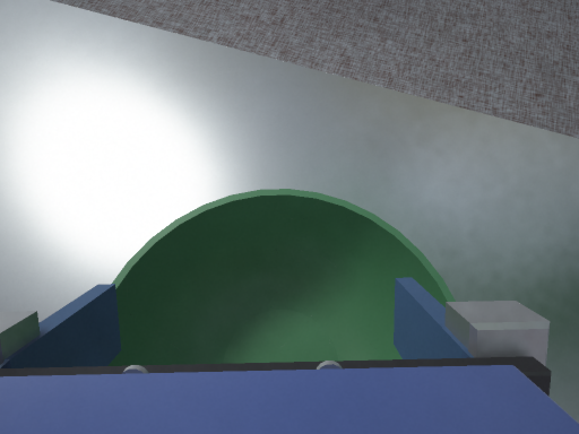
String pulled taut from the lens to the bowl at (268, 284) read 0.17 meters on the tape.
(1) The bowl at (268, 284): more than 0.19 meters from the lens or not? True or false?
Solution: false
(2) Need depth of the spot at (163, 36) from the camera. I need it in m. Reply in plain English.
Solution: The z-distance from the camera to the spot at (163, 36) is 0.24 meters.
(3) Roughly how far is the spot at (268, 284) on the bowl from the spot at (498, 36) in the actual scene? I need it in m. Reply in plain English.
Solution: The distance from the spot at (268, 284) on the bowl to the spot at (498, 36) is 1.08 meters.
